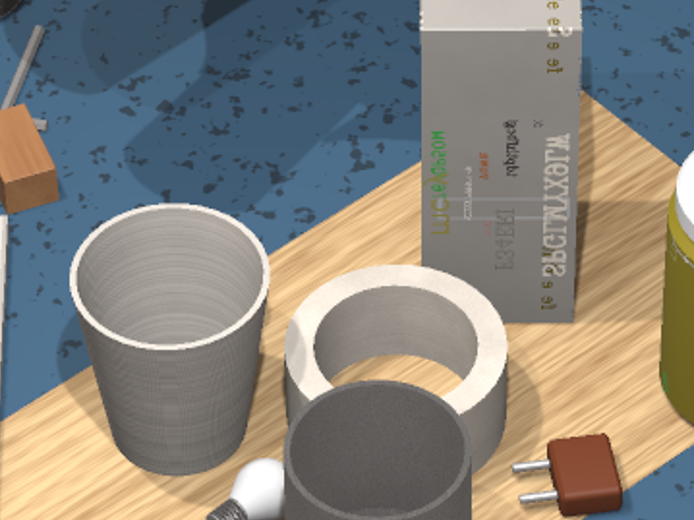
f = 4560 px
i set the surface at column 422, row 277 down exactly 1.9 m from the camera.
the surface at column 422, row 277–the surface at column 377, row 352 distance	0.05 m
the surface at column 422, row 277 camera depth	1.9 m
